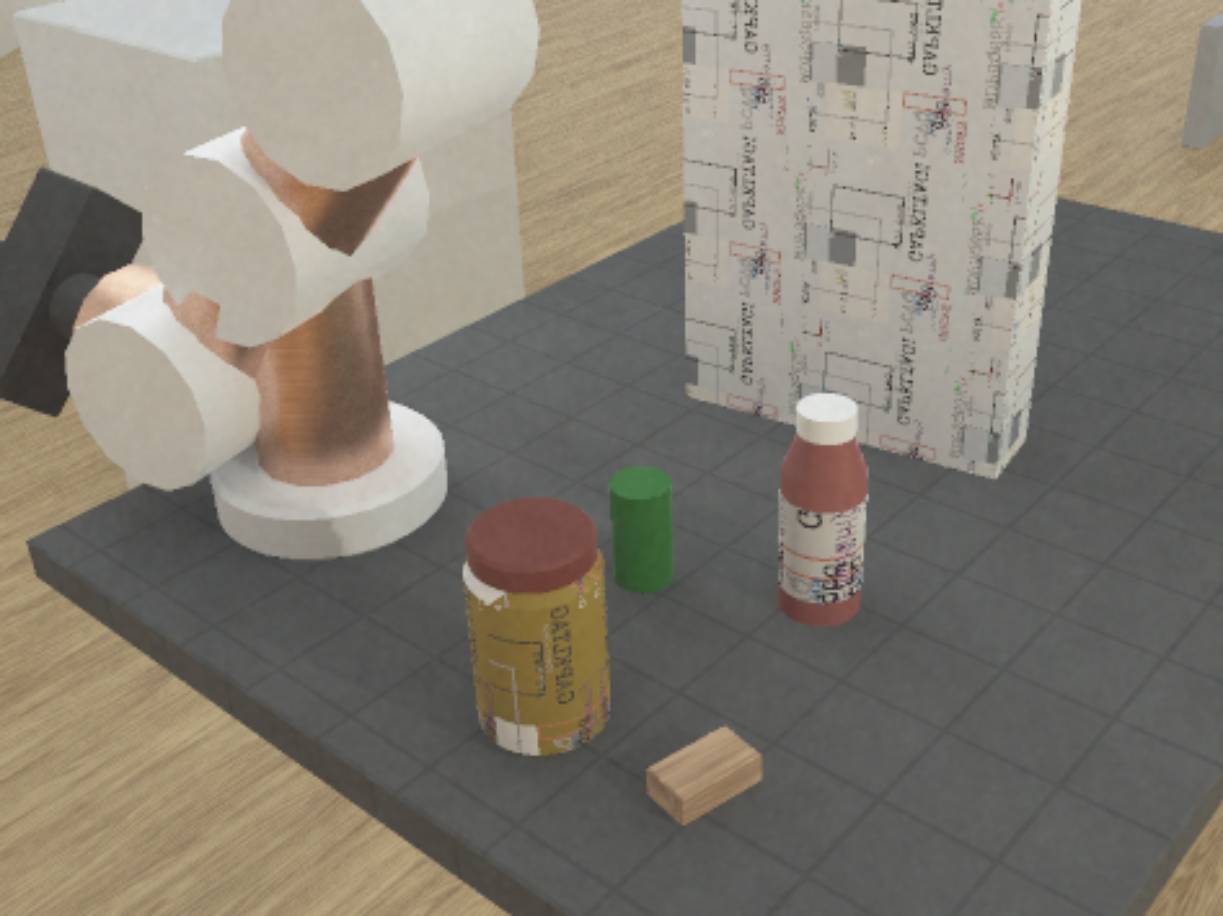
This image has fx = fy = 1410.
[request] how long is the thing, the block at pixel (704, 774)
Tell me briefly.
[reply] 1.9 inches.
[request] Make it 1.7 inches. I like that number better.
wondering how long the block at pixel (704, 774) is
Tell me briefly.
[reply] 1.9 inches, roughly.
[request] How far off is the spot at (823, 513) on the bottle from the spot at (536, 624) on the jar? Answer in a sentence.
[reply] I'd say 6.8 inches.
